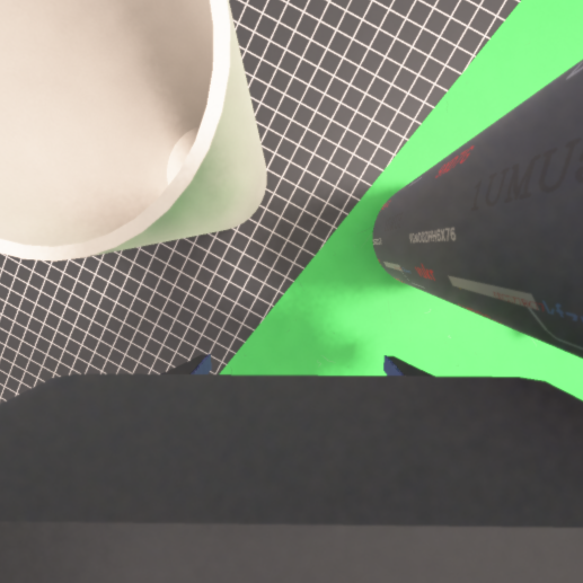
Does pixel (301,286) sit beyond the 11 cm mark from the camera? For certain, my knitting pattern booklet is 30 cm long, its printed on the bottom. Yep
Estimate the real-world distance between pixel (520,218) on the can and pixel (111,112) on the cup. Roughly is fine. 14 cm
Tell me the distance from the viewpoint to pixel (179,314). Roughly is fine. 16 cm
